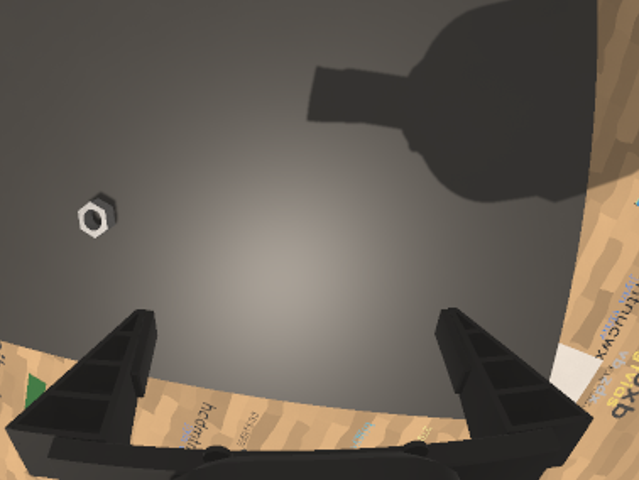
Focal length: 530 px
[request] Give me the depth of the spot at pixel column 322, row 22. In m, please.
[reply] 0.21 m
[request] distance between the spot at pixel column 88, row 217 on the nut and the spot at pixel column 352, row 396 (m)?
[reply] 0.159 m
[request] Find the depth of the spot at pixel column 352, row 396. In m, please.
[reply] 0.258 m
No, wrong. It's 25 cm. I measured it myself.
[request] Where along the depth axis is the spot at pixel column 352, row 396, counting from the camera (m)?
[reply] 0.25 m
